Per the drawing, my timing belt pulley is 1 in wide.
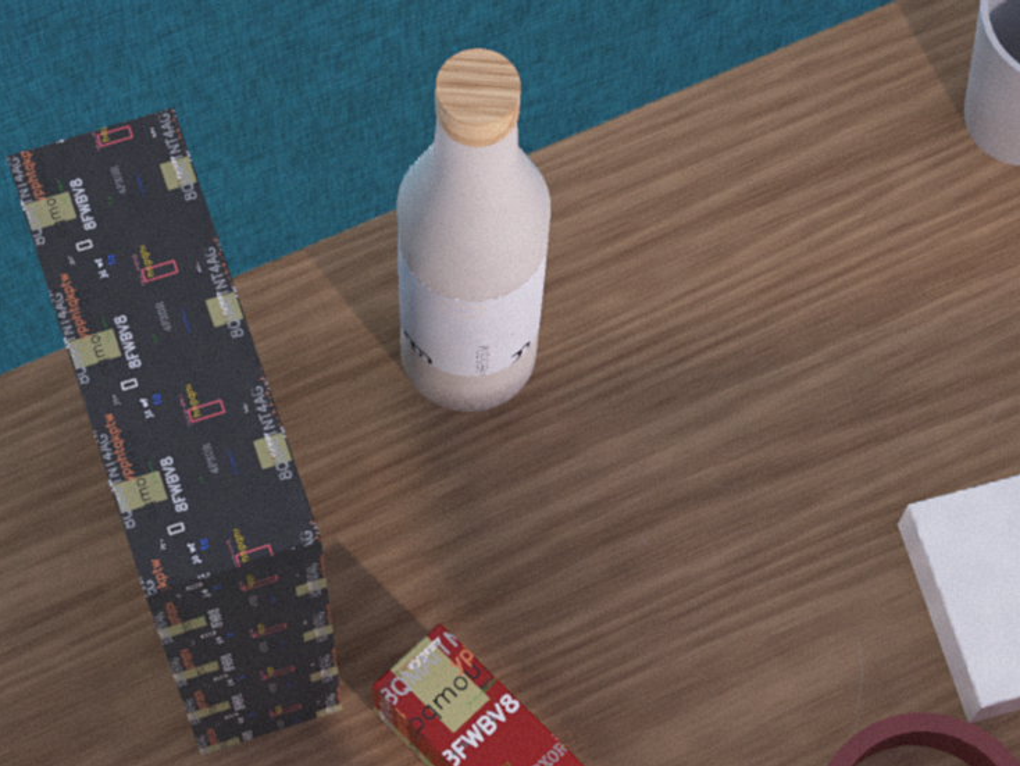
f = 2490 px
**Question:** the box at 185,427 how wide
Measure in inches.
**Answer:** 2.4

